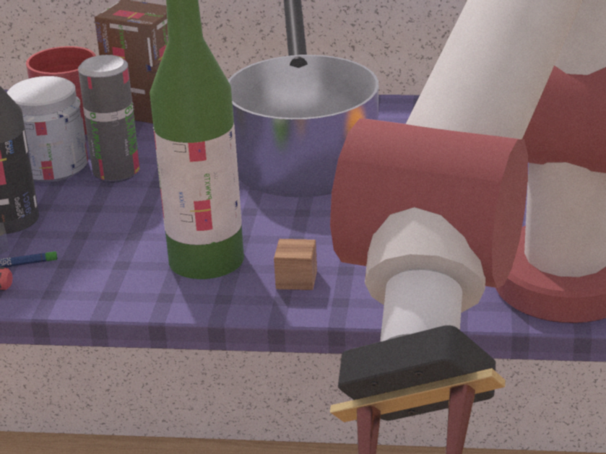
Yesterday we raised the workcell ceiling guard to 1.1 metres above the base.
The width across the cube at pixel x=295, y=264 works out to 0.04 metres.
